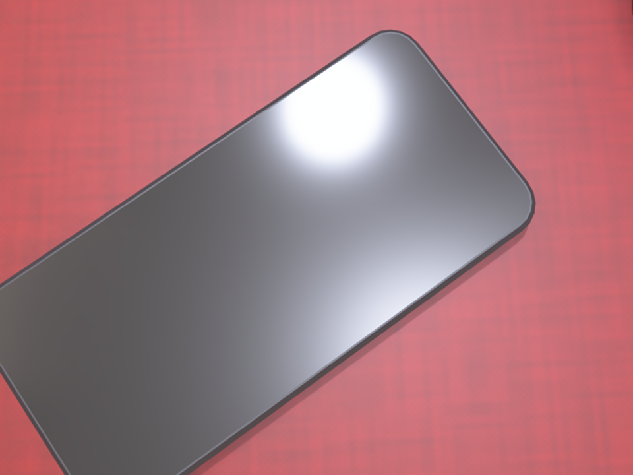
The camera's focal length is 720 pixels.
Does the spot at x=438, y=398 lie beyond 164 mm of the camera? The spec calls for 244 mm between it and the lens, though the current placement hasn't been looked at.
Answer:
yes
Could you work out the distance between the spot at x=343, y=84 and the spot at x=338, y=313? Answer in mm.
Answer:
about 65 mm
